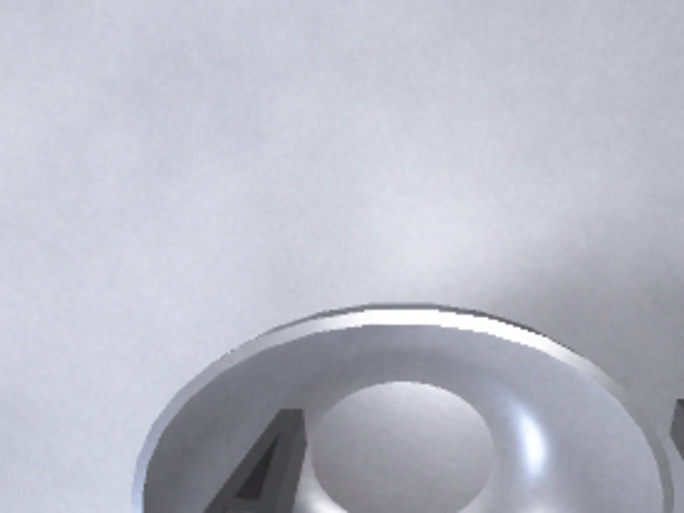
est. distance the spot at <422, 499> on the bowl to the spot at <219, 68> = 15 centimetres.
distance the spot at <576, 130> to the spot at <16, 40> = 16 centimetres.
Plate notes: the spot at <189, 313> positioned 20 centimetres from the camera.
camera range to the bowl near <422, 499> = 21 centimetres.
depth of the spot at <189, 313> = 20 centimetres.
